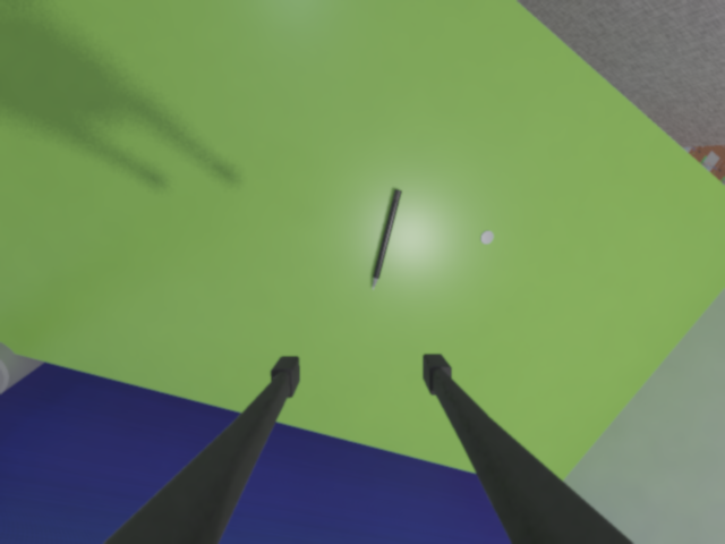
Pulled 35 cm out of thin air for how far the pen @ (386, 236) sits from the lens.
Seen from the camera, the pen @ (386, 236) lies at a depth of 41 cm.
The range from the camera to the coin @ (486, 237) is 45 cm.
